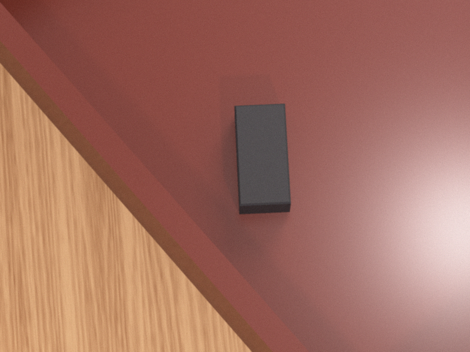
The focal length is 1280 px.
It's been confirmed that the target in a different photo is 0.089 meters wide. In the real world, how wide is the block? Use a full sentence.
The physical width of the block comes out to 0.027 meters.
